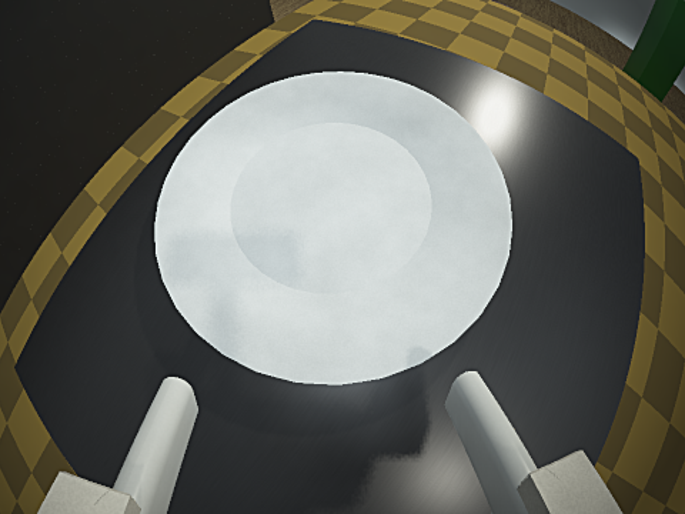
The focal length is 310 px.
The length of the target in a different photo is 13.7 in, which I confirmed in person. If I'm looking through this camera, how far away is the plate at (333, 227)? 7.2 in.
